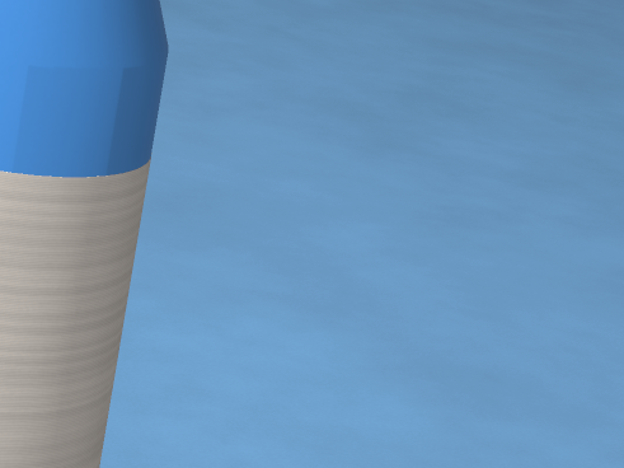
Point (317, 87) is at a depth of 112.6 cm.
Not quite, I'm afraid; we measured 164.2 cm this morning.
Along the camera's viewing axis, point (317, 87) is 164.2 cm out.
